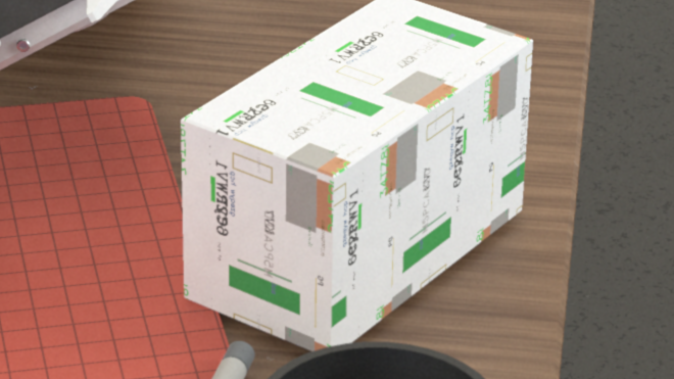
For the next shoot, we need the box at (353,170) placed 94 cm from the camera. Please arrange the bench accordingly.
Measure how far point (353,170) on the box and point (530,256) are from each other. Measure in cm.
11.8
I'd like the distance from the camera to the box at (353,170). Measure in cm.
81.9
